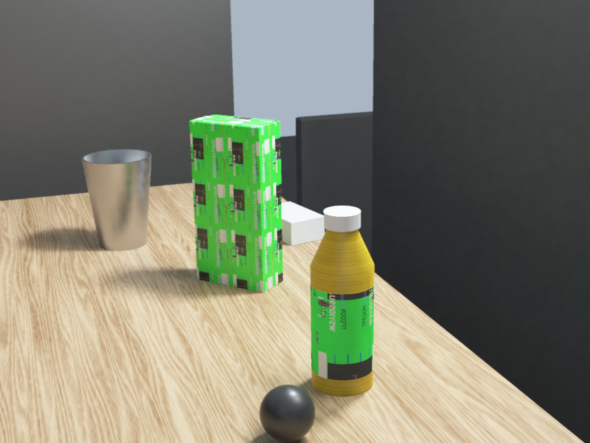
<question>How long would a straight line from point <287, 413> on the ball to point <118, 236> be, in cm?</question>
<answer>52.1</answer>
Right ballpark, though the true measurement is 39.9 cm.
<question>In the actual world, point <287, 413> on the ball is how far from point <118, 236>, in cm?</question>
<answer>39.9</answer>
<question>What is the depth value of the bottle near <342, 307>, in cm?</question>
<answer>57</answer>
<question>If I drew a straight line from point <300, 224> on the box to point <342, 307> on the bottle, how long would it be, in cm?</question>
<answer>31.7</answer>
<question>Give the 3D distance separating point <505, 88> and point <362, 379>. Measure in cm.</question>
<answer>39.6</answer>
